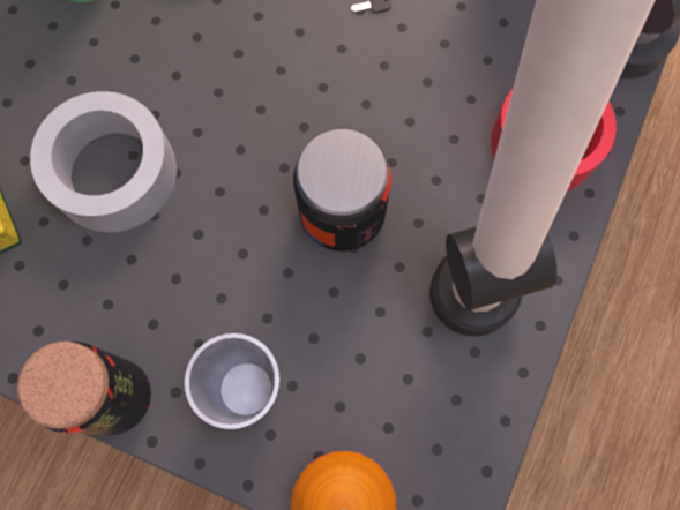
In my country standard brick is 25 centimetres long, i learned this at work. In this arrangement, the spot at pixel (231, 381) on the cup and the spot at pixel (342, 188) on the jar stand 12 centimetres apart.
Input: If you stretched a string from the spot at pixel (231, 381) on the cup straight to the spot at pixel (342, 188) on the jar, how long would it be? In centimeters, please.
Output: 12 cm, as you mentioned.
